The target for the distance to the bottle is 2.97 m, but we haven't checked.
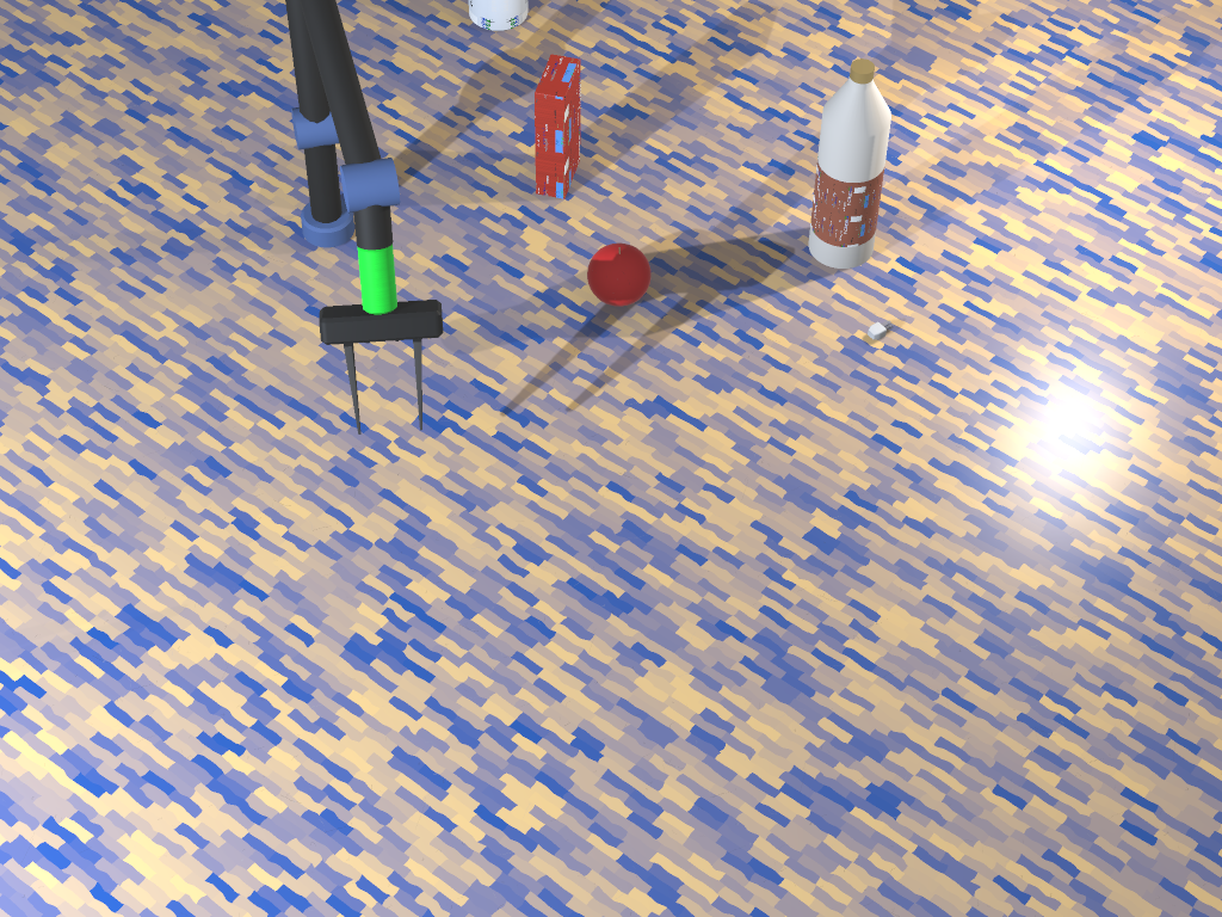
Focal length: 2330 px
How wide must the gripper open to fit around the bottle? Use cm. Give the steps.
Depth ≈ 300.4 cm
Endpoints: (818, 160), (883, 167)
Apparent size = √((883 - 818)² + (167 - 160)²) = 65 px
Physical size = depth · apparent size / focal length = 300.4 · 65 / 2330 = 8.4 cm
